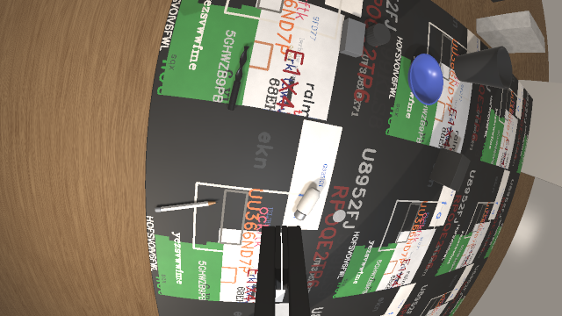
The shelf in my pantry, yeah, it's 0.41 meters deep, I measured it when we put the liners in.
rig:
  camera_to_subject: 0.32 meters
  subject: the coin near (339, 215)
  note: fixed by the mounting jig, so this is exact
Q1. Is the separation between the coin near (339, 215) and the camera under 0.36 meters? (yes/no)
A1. yes

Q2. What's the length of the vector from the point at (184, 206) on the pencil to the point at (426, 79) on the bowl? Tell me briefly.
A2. 0.39 meters

